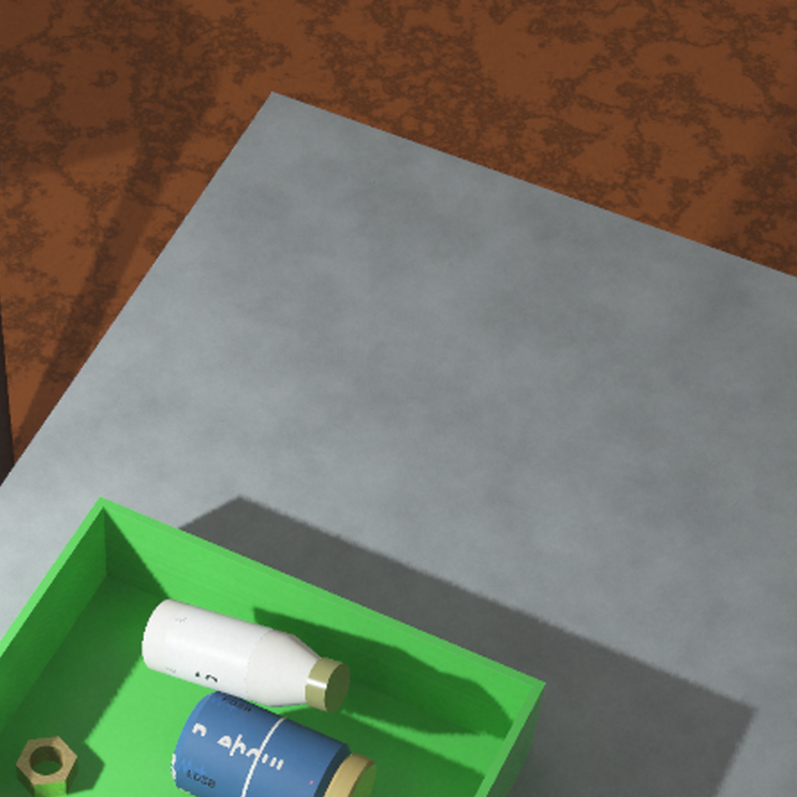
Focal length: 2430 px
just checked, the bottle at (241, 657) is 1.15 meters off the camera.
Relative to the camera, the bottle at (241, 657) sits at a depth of 1.15 meters.
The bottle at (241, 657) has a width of 0.03 meters.
